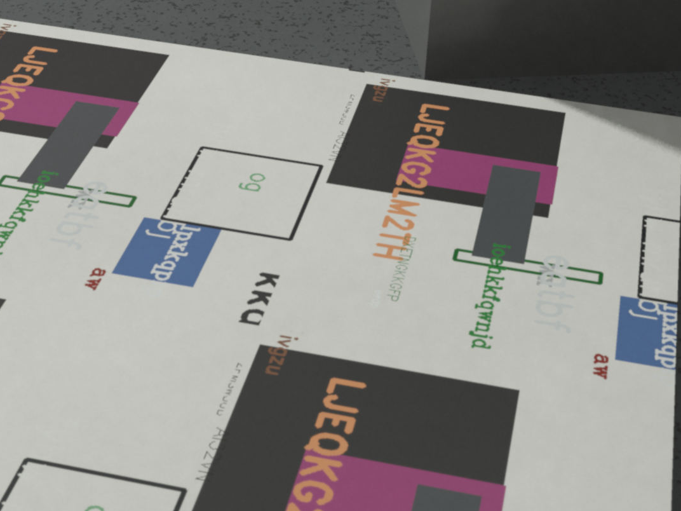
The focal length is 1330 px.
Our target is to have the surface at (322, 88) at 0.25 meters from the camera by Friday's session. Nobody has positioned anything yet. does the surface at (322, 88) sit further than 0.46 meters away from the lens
Nope
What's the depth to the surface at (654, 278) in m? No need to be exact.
Approximately 0.28 meters
